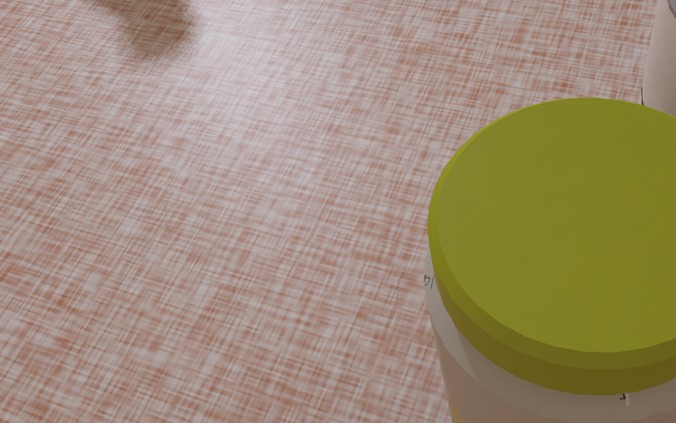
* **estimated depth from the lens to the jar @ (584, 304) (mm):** 119
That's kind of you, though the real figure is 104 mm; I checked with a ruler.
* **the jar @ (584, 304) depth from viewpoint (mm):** 104
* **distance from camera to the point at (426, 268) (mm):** 132
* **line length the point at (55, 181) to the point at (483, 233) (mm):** 222
